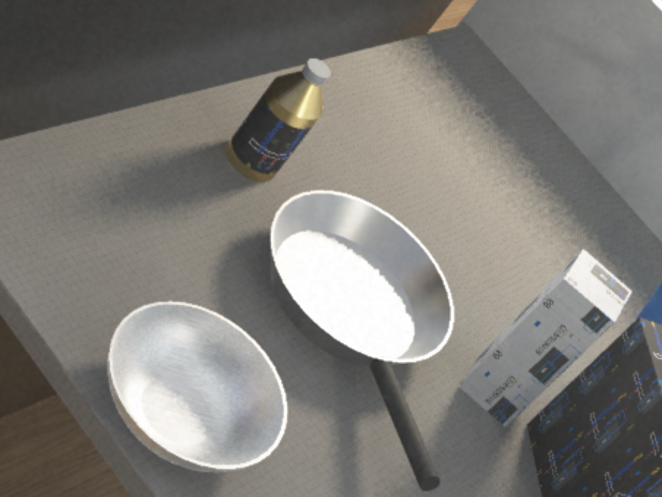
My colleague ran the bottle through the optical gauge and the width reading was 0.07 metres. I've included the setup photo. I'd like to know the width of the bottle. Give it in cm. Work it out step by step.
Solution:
True size = 7.0 cm (from the question)
There's nothing to calculate: the width is 7.0 cm.
